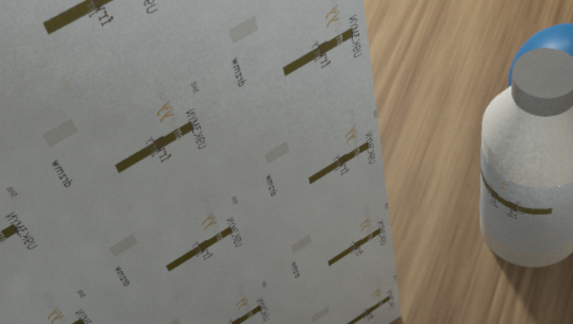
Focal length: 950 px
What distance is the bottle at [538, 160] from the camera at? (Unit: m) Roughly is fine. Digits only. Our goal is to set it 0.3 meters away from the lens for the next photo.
0.44
